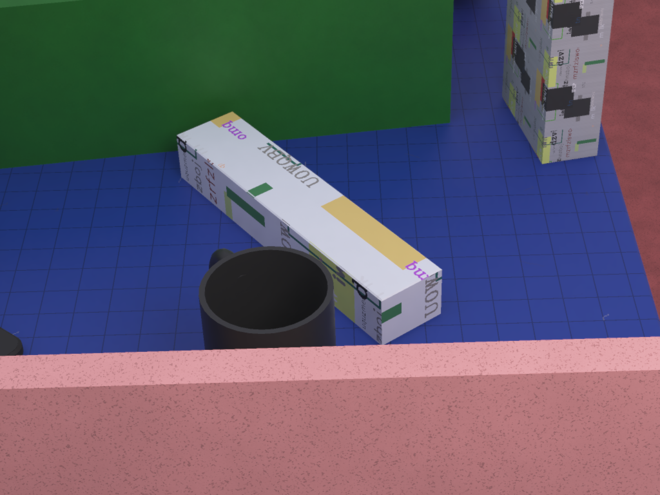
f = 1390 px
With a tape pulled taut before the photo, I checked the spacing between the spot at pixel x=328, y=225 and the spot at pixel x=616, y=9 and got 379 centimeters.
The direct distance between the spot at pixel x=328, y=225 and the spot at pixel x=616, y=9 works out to 379 centimeters.
